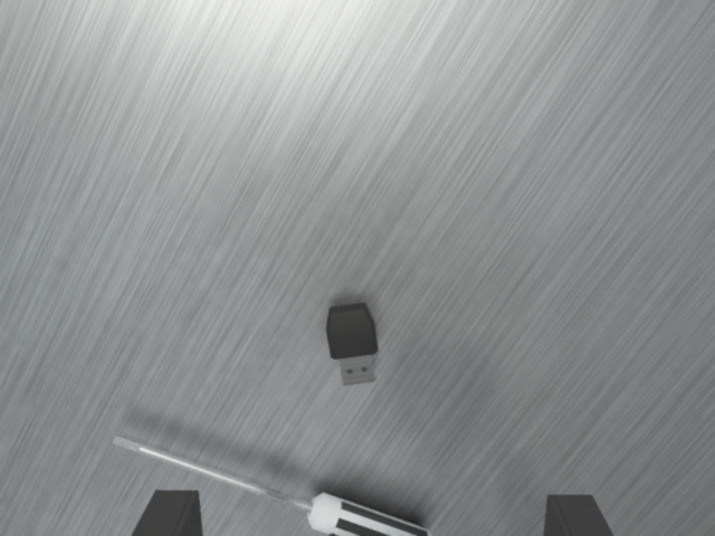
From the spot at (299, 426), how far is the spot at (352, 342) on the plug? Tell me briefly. Somewhere around 45 mm.
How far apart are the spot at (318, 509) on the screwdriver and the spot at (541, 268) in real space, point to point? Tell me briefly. 123 mm or so.
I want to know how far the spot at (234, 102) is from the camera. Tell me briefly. It's 194 mm away.
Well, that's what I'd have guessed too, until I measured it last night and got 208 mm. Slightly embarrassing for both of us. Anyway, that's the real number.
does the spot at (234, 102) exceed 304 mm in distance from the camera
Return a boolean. False
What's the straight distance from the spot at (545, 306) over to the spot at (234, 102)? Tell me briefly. 139 mm
